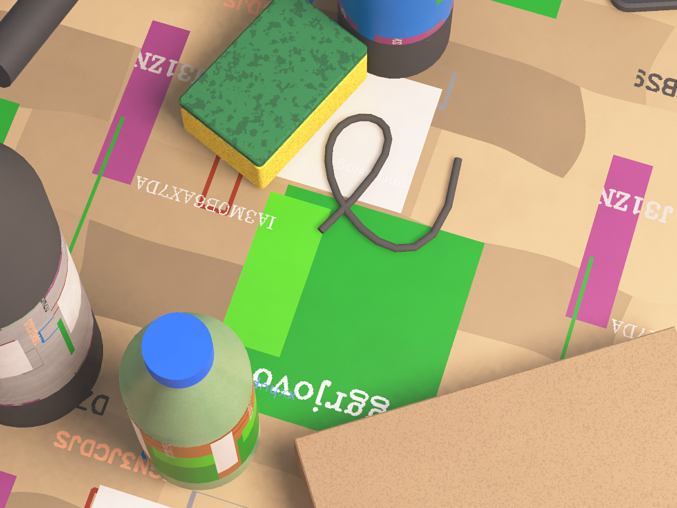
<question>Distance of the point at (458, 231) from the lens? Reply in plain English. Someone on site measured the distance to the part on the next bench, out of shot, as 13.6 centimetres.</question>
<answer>The depth is 98.4 centimetres.</answer>
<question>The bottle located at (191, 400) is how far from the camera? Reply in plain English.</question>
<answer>That's 83.2 centimetres.</answer>
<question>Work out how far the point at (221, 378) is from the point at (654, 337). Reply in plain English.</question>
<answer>~22.3 centimetres</answer>
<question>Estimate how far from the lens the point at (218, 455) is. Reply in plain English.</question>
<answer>Approximately 88.5 centimetres.</answer>
